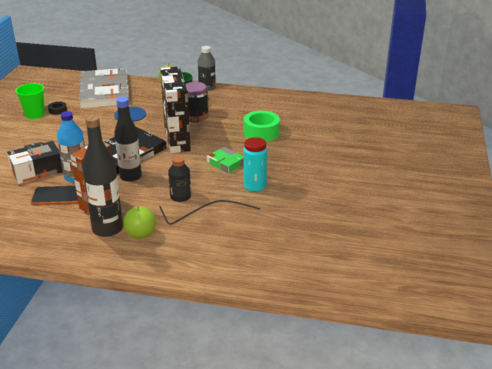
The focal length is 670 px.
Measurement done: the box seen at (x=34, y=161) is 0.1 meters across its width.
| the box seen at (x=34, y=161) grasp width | 0.1 meters |
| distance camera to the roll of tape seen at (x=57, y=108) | 2.35 meters |
